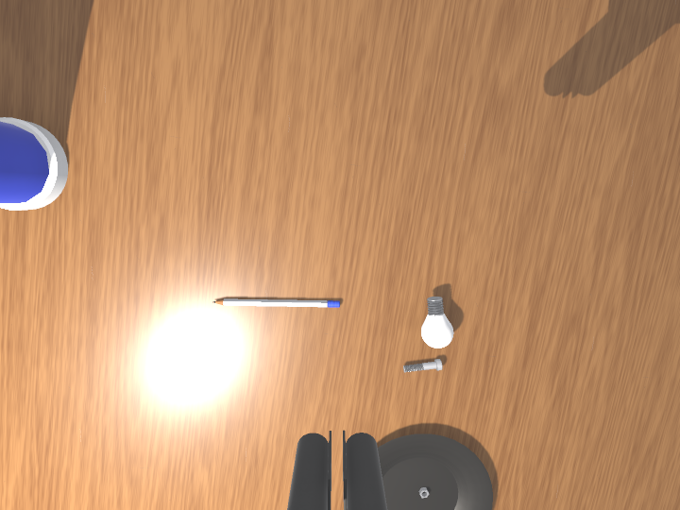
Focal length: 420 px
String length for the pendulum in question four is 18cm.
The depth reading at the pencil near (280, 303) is 44.8cm.
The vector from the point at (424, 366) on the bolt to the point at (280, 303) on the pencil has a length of 17.4cm.
